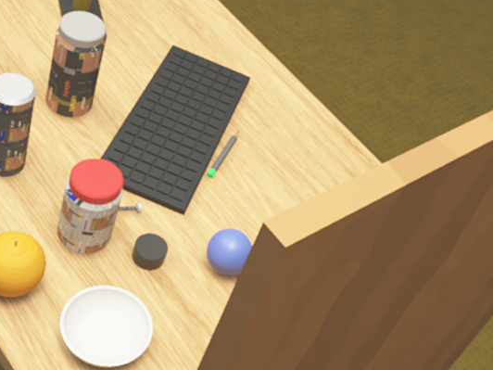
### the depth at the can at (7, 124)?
About 1020 millimetres

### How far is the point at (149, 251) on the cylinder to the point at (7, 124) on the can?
About 222 millimetres

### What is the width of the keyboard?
About 131 millimetres

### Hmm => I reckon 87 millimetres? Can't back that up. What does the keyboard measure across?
About 131 millimetres

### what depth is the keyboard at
About 1210 millimetres

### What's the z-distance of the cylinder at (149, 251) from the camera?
About 1043 millimetres

